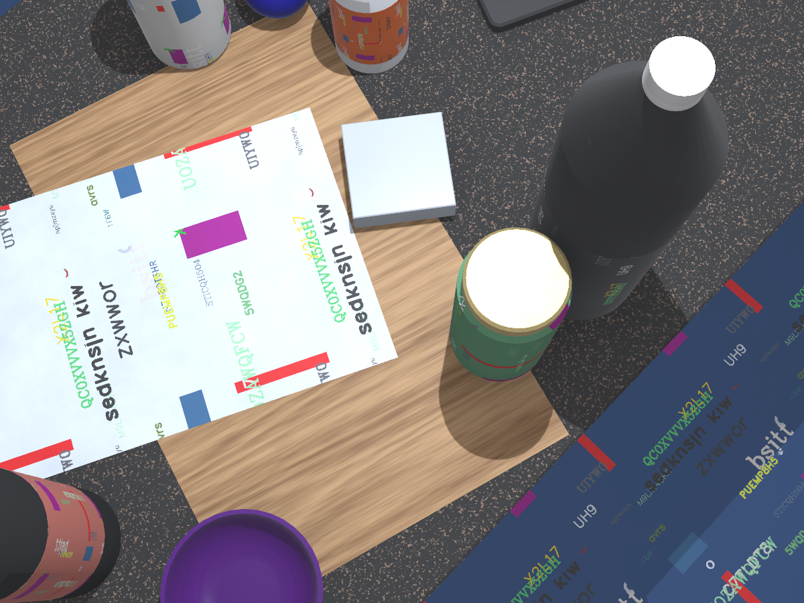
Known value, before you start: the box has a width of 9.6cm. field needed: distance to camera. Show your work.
Actual size = 9.6 cm (given)
Opposite edges: (348, 176), (449, 163)
Size in the image = √((449 − 348)² + (176 − 163)²) = 102 px
Focal length ≈ 1040 px
Depth = focal length × actual size / size in the image = 1040 × 9.6 / 102 = 97.9 cm
